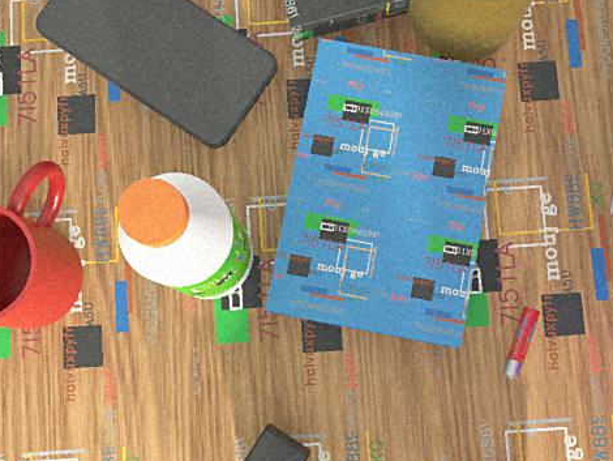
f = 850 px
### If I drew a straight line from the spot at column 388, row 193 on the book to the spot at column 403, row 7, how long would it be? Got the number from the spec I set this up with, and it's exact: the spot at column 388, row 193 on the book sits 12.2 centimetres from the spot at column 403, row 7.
12.2 centimetres

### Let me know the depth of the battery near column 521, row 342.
Depth: 50.2 centimetres.

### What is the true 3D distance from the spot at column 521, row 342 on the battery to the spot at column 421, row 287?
Straight line: 6.8 centimetres.

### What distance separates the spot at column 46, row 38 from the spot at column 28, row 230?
15.7 centimetres

